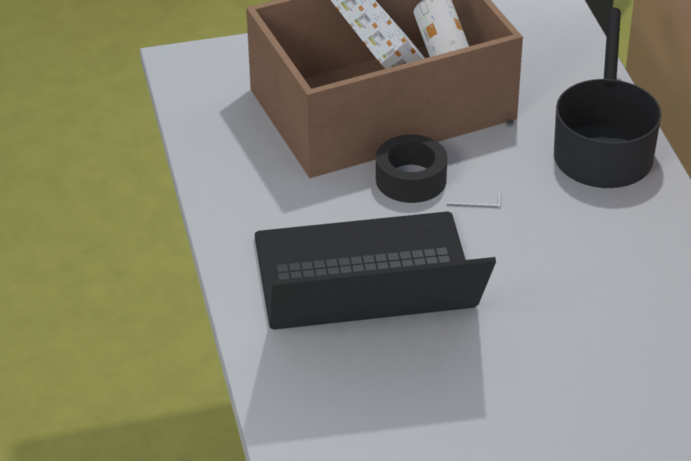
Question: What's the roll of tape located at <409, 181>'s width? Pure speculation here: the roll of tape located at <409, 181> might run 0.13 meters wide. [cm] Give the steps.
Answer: Distance from the camera ≈ 289.1 cm
Edges: (375, 168), (446, 168)
Apparent span = 446 - 375 = 71 px
Focal length ≈ 1820 px
True span = distance from the camera * apparent span / focal length = 289.1 * 71 / 1820 = 11.3 cm
